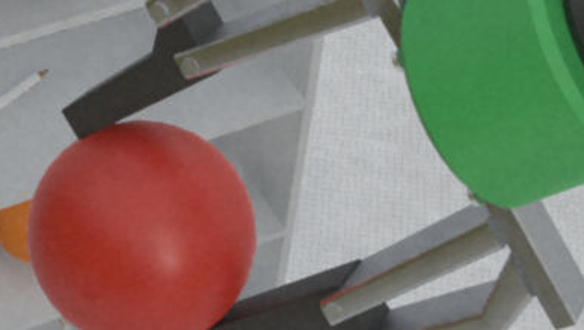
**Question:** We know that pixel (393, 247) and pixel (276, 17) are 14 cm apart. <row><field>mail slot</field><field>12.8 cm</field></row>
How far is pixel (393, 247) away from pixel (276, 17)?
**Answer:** 14 cm

